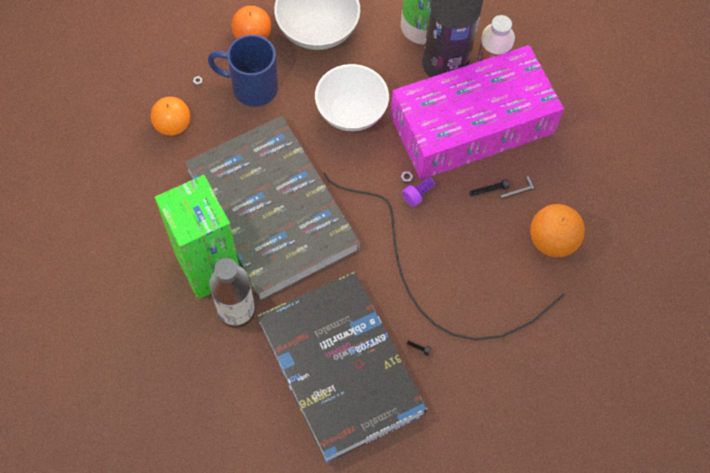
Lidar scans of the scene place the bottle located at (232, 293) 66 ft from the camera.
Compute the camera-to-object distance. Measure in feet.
That 66 ft doesn't fit this picture. I'd estimate 4.6 ft.

